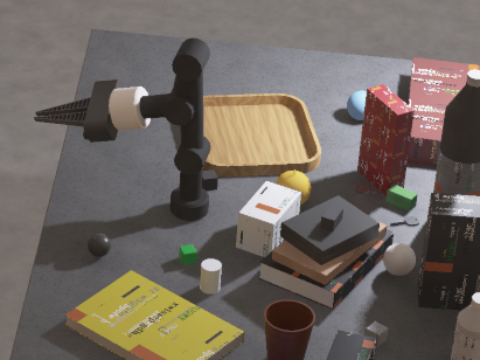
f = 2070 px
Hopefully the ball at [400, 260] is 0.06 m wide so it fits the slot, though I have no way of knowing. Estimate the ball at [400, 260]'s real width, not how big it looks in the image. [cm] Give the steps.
Depth ~ 356.7 cm
Opposite edges: (388, 270), (410, 248)
Size in pixels = sqrt((410 - 388)**2 + (270 - 248)**2) = 31 px
True size = depth * size in pixels / focal length = 356.7 * 31 / 2070 = 5.3 cm
